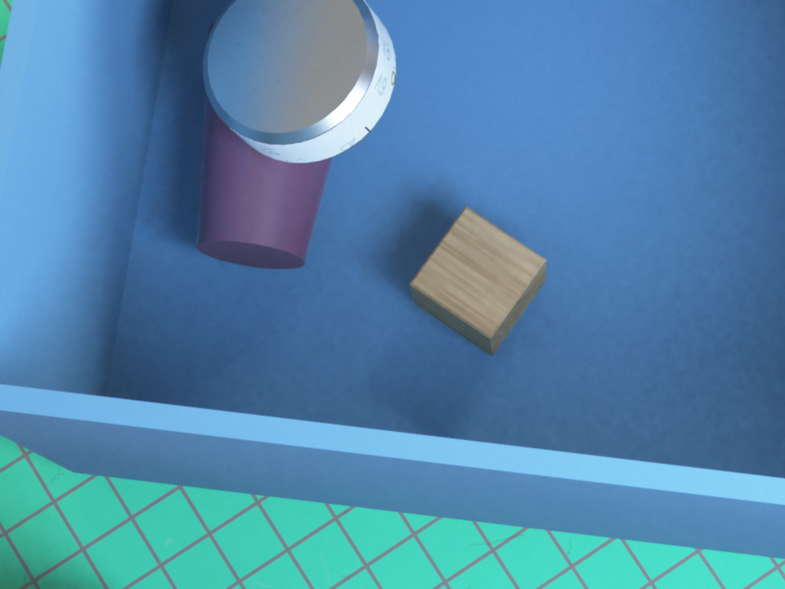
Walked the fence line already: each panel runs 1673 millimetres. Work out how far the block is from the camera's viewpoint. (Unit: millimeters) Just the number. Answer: 898
